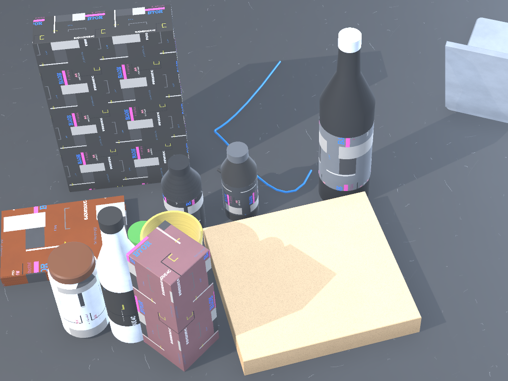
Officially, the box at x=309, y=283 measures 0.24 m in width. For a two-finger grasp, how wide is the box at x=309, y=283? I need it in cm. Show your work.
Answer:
Real span = 24.0 cm, as given
No estimate is needed, so the answer is 24.0 cm.
